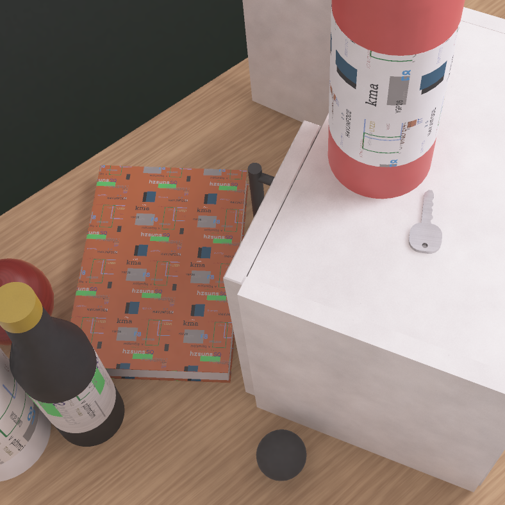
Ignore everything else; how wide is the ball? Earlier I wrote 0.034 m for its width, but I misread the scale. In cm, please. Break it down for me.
Distance ≈ 72.9 cm
Opposite edges: (256, 455), (306, 455)
Apparent size = 306 − 256 = 50 px
Focal length ≈ 880 px
True size = distance × apparent size ÷ focal length = 72.9 × 50 ÷ 880 = 4.1 cm
